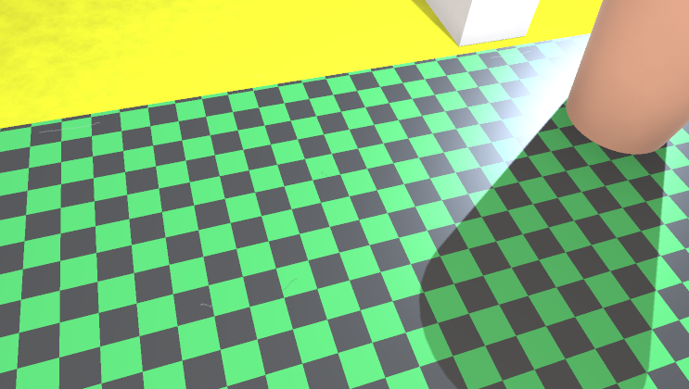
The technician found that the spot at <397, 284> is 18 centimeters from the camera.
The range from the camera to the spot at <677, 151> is 23 centimeters.
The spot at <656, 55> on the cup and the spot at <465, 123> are 7.7 centimeters apart.
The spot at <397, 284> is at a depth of 18 centimeters.
